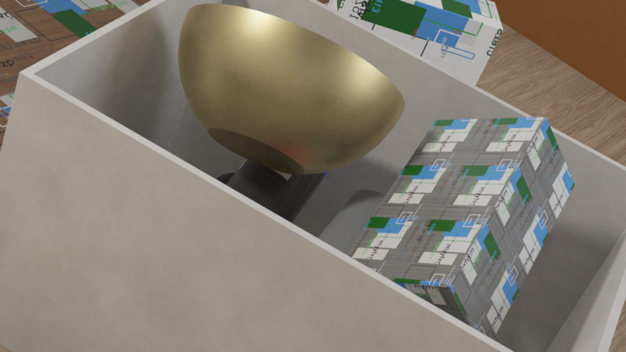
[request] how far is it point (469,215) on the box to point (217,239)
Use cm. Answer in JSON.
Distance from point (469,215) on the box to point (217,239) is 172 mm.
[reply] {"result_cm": 17.2}
